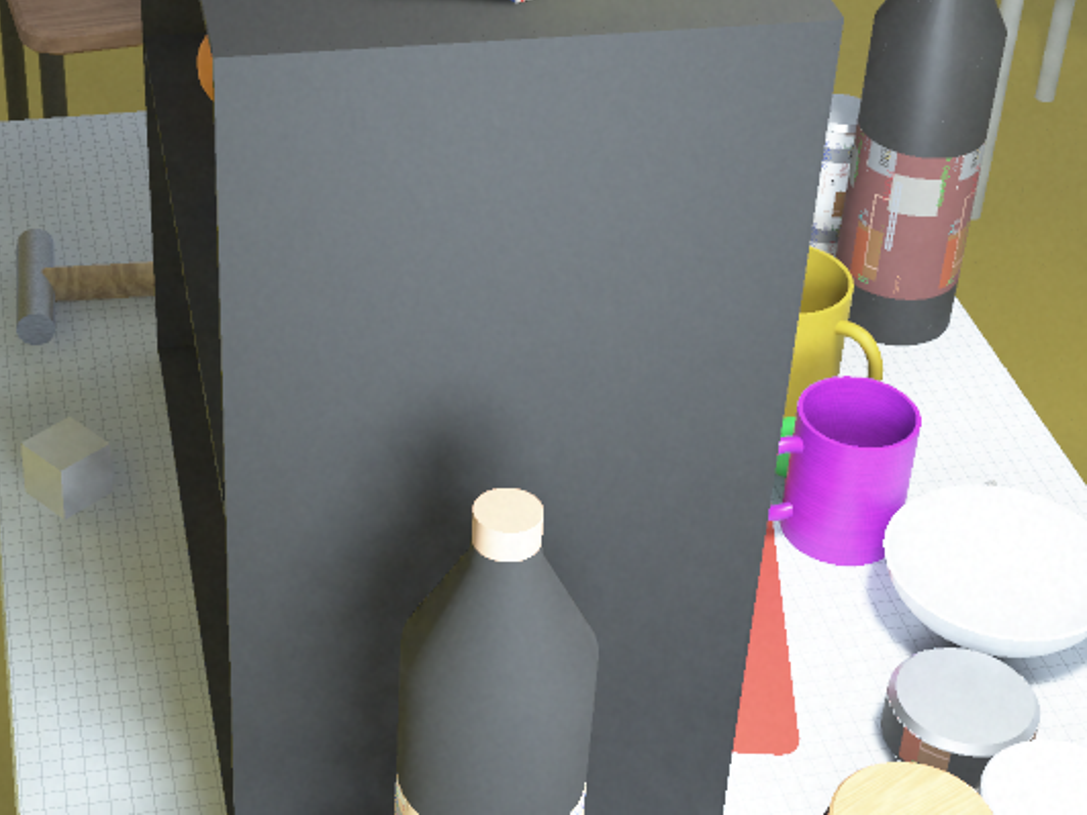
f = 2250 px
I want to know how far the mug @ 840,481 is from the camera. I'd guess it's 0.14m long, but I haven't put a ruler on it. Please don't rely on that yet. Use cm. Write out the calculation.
Actual span ~ 11.8 cm
Opposite edges: (825, 563), (861, 378)
Span in pixels = sqrt((861 - 825)**2 + (563 - 378)**2) = 188 px
Distance = focal length * actual span / span in pixels = 2250 * 11.8 / 188 = 141.2 cm
